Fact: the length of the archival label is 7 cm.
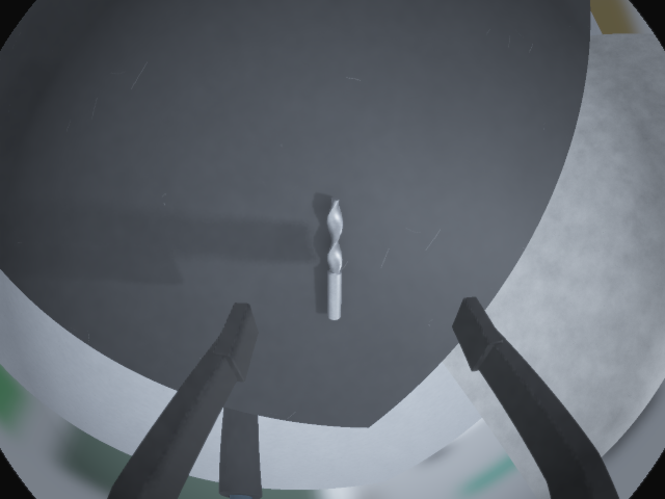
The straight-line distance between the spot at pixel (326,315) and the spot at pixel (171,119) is 14.3 cm.
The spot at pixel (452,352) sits 52.9 cm from the camera.
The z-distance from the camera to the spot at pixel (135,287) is 11.3 cm.
